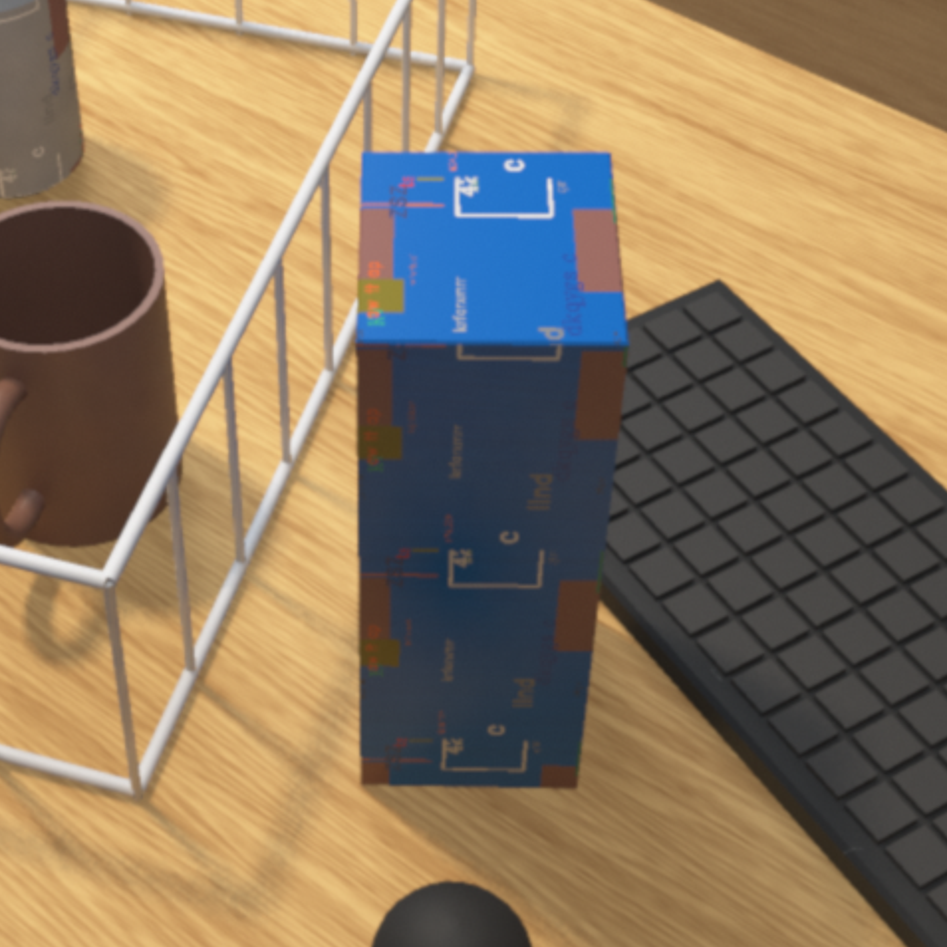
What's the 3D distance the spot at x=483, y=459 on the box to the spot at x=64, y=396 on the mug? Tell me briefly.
18.7 cm

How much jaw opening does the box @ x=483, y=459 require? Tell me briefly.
That'd be about 7 cm.

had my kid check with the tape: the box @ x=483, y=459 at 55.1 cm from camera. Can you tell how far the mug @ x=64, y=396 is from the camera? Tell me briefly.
The depth is 67.6 cm.

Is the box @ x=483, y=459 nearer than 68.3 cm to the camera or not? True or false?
True

